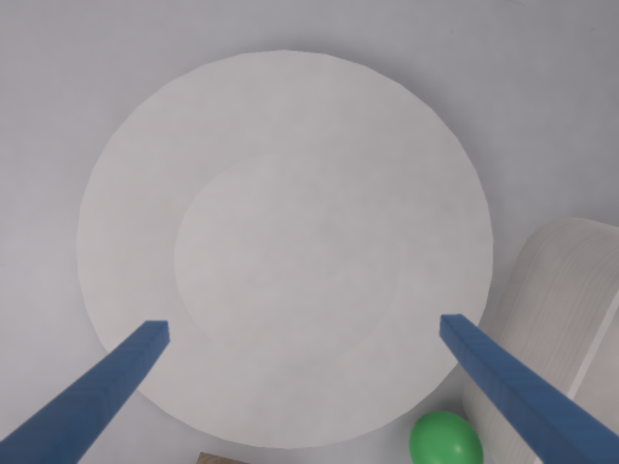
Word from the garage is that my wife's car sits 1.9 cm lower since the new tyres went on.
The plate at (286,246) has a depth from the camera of 21.1 cm.
